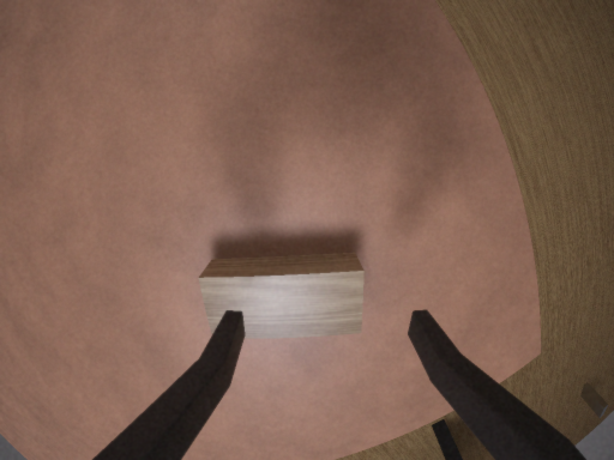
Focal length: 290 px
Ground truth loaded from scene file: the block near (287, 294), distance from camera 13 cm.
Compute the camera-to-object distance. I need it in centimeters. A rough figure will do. It's 13 cm away.
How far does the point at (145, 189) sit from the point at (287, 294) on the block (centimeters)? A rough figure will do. It comes to 9 cm.
